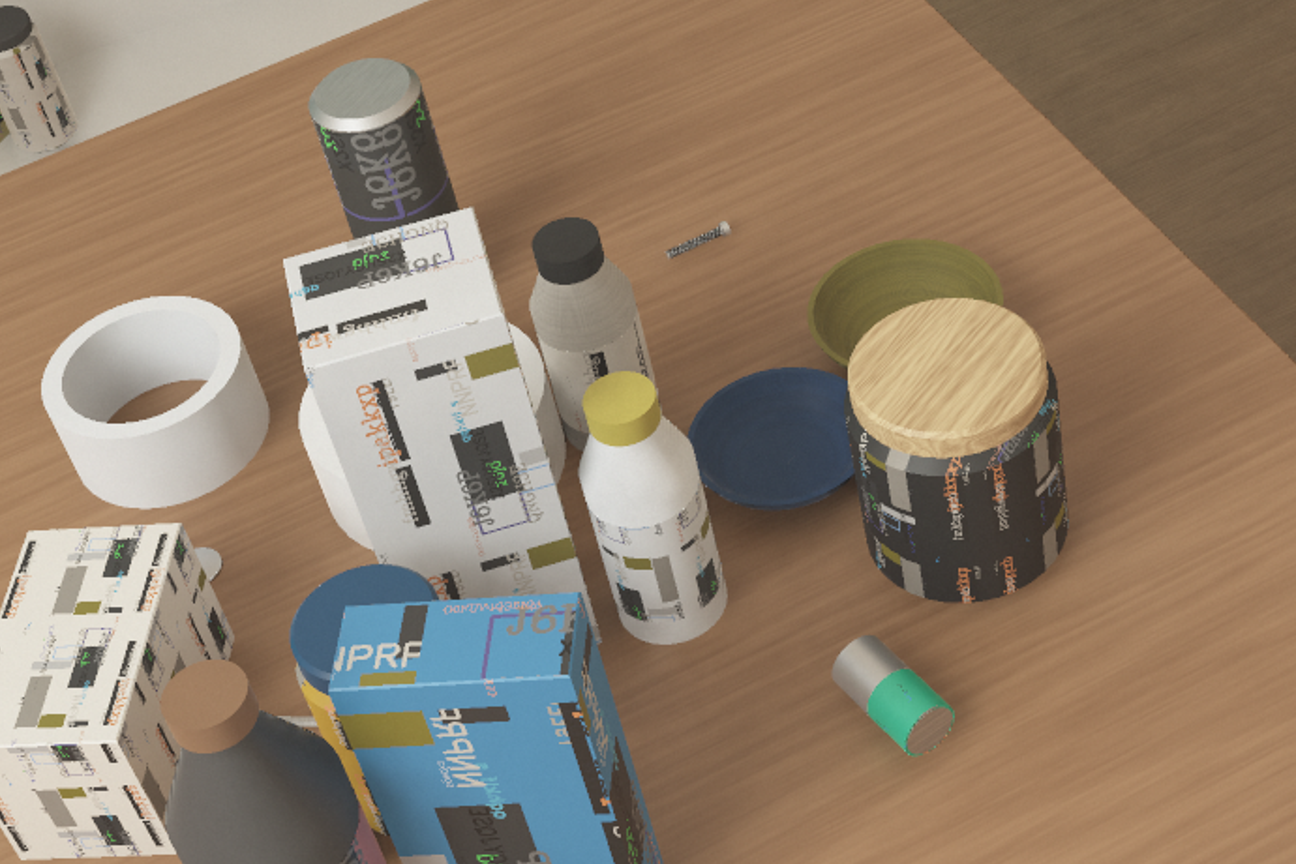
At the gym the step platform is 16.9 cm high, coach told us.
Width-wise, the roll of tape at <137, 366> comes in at 9.3 cm.
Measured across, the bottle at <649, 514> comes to 4.6 cm.
